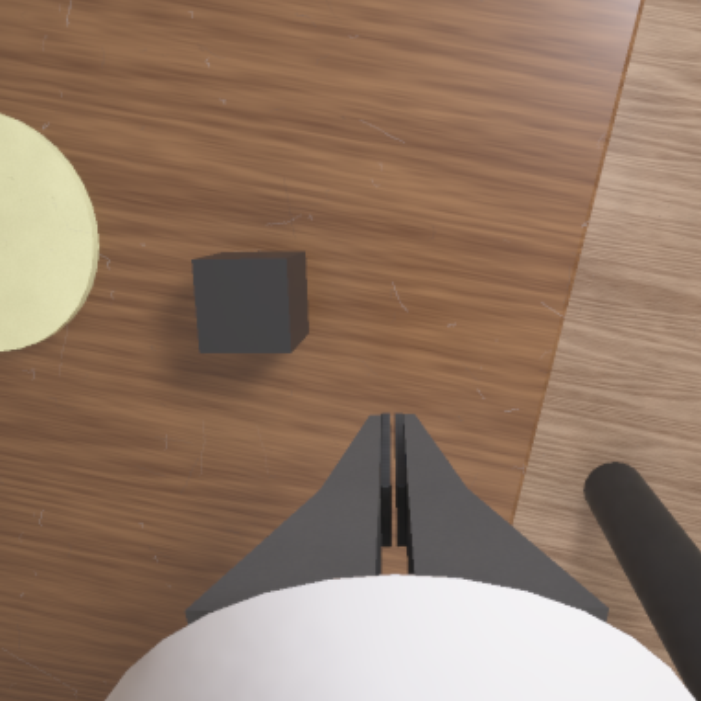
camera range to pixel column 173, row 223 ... 0.22 metres.
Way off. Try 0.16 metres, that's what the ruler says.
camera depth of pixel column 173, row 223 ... 0.16 metres.
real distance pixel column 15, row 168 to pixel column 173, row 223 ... 0.04 metres.
